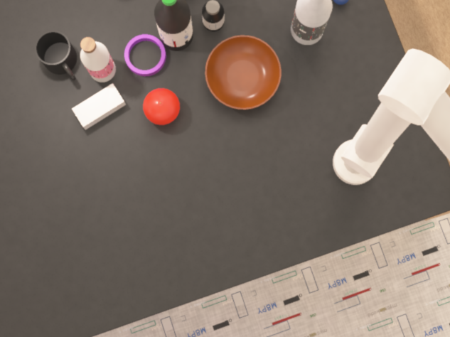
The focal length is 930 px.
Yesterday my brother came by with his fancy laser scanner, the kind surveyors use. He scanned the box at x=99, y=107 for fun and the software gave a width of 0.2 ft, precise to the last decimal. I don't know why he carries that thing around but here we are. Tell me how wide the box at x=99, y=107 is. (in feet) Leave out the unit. 0.2
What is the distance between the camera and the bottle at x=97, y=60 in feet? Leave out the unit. 7
